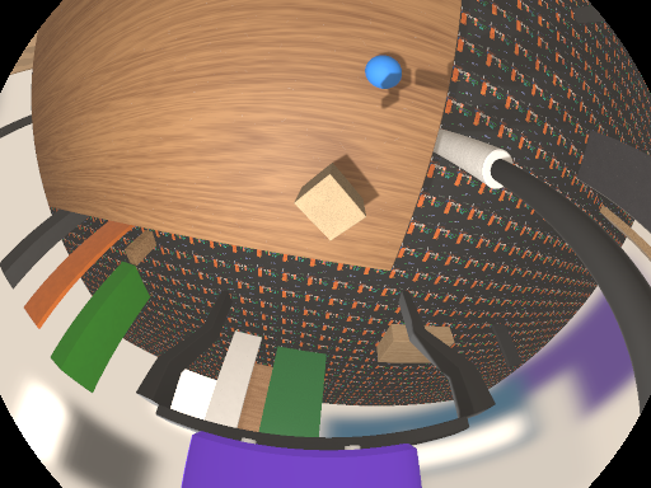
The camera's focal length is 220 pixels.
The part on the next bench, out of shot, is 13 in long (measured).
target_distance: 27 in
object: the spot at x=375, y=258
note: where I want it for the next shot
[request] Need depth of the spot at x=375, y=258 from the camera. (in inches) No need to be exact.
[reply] 21
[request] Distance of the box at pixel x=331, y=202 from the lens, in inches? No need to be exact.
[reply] 14
